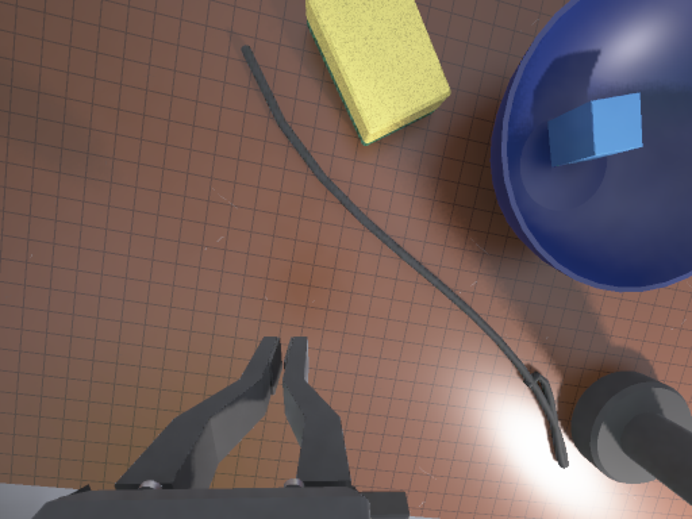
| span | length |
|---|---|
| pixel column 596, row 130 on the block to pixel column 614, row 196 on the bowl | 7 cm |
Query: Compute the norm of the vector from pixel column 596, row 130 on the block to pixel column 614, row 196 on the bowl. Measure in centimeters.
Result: 7 cm
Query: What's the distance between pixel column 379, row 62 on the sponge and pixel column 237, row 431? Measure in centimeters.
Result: About 20 cm
